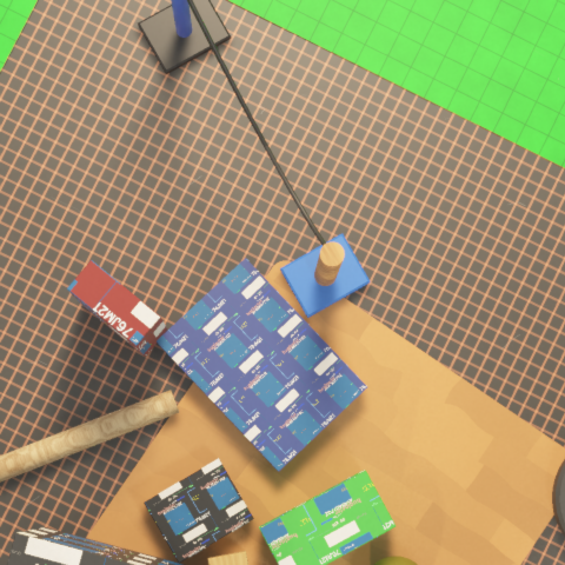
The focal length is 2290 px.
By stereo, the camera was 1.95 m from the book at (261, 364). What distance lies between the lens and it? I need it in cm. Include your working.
Distance from the camera ≈ 195.0 cm, as given
No estimate is needed, so the answer is 195.0 cm.
